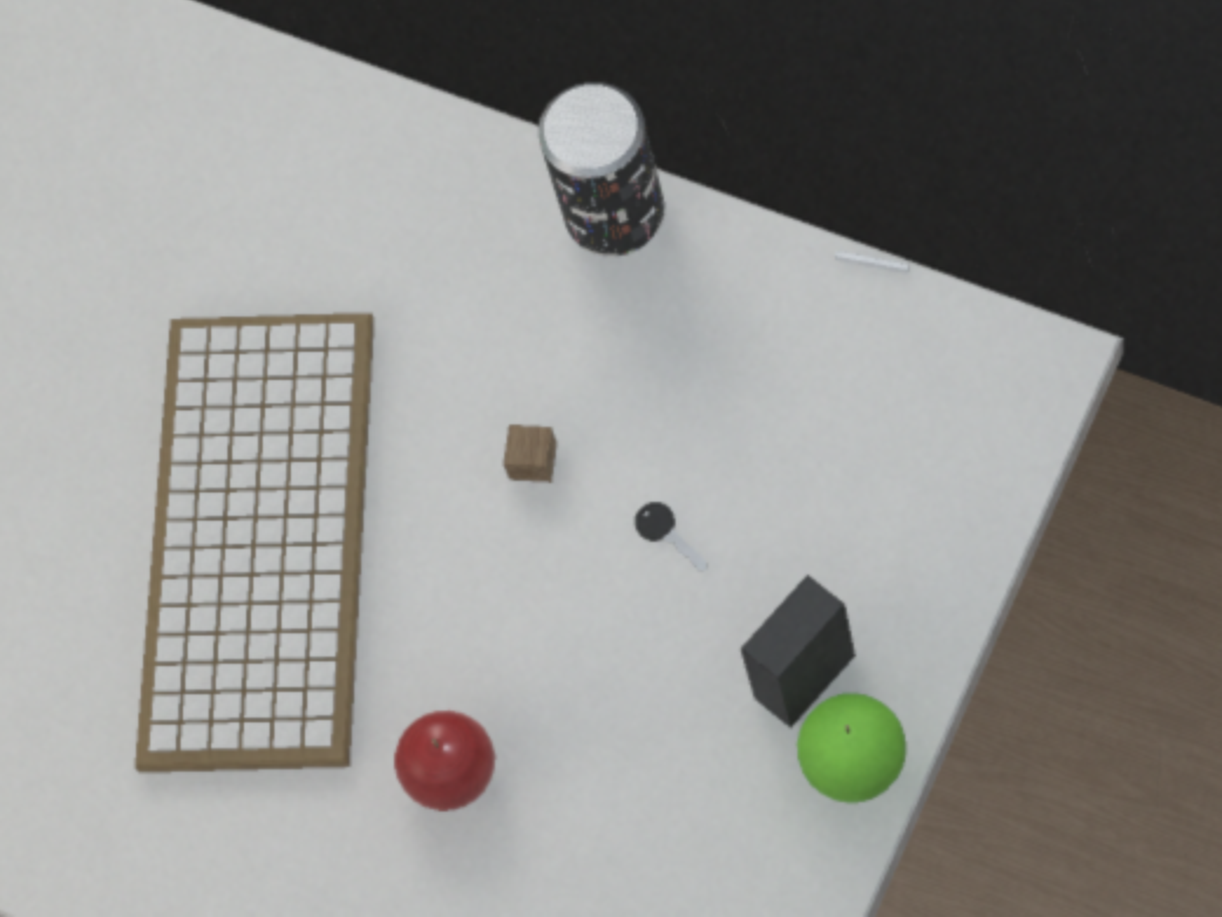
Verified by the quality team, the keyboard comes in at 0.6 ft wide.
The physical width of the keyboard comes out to 0.6 ft.
